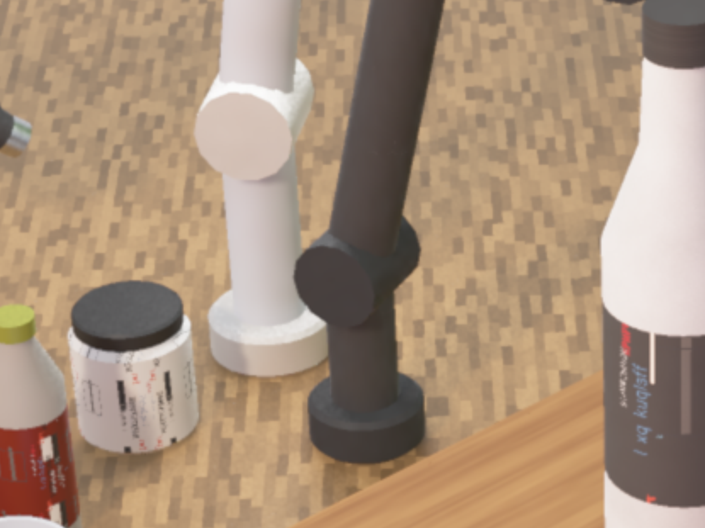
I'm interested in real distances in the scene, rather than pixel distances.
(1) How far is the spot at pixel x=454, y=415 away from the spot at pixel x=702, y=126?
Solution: 43.6 inches.
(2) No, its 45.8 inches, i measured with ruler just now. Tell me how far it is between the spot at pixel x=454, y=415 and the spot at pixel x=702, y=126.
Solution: 45.8 inches.
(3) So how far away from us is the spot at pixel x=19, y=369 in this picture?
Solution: 80.7 inches.
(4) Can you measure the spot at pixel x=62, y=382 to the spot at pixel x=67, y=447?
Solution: 2 inches.
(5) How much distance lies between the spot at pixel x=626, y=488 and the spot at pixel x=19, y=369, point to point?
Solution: 37.1 inches.
